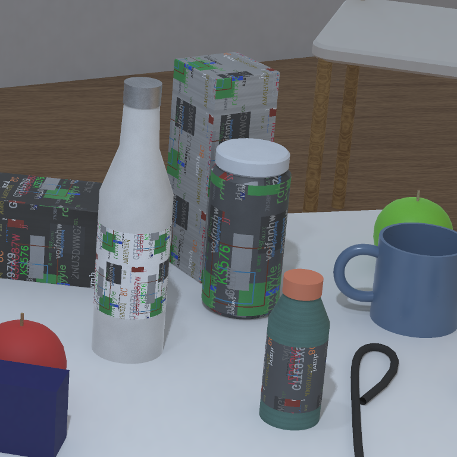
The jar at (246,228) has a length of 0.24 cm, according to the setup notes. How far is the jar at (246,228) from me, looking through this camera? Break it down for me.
0.24 cm can't be right, so I'll go by the picture.
Real span ≈ 15.7 cm
Opposite edges: (237, 318), (254, 138)
Span in the image = sqrt((254 - 237)^2 + (318 - 138)^2) = 181 px
Focal length ≈ 1650 px
Depth = focal length * real span / span in the image = 1650 * 15.7 / 181 = 143.1 cm
